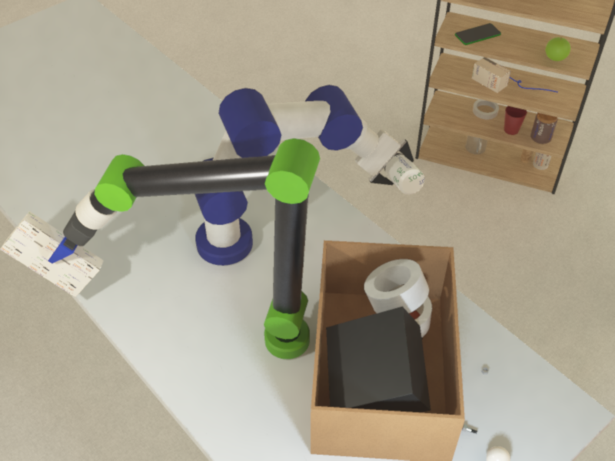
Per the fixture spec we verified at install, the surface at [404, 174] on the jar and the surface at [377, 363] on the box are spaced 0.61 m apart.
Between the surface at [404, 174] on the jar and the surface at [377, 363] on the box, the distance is 0.61 m.
